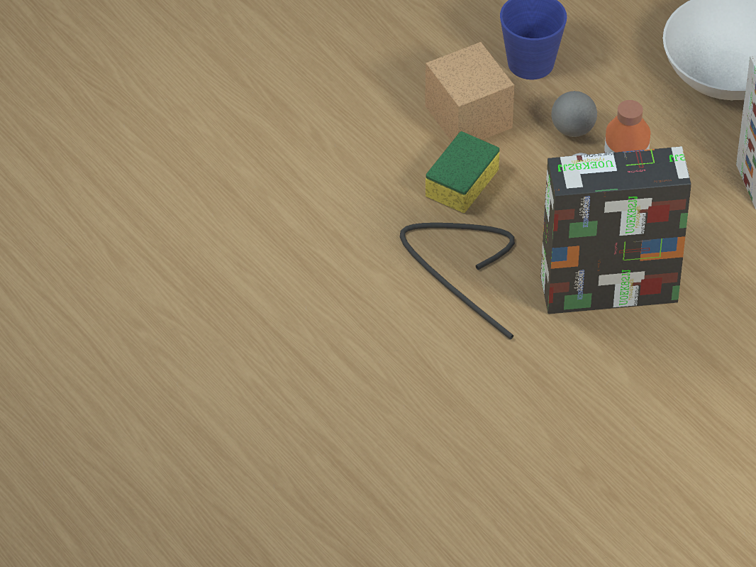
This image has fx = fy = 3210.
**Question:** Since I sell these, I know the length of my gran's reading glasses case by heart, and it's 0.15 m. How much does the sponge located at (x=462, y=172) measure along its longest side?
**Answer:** 0.1 m

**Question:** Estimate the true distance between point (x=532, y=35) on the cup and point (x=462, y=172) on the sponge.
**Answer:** 0.27 m

